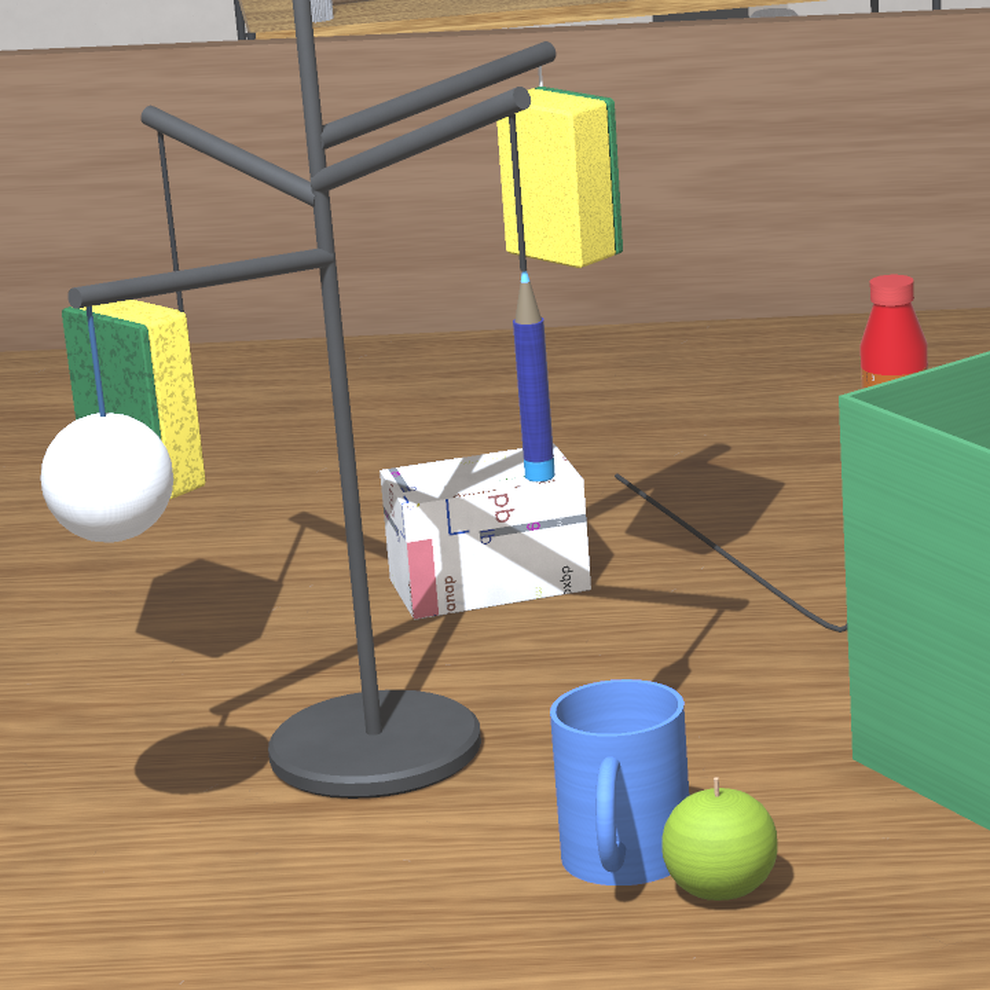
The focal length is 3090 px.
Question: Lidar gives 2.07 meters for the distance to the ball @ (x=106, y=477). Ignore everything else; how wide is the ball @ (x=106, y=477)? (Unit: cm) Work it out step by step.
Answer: Distance from the camera: about 207.0 cm, as given
Edge pixels: (41, 477), (172, 477)
Size in the image = 172 - 41 = 131 px
Physical size = distance from the camera * size in the image / focal length = 207.0 * 131 / 3090 = 8.8 cm
